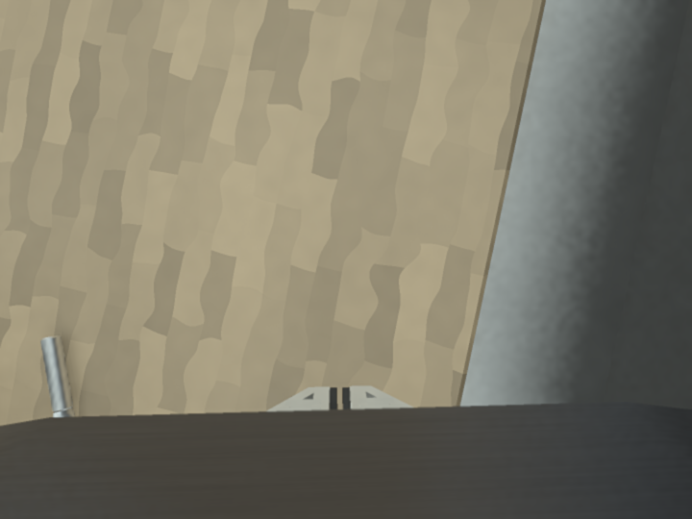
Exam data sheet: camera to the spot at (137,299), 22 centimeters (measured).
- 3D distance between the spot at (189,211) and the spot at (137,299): 5 centimeters
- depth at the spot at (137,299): 22 centimeters
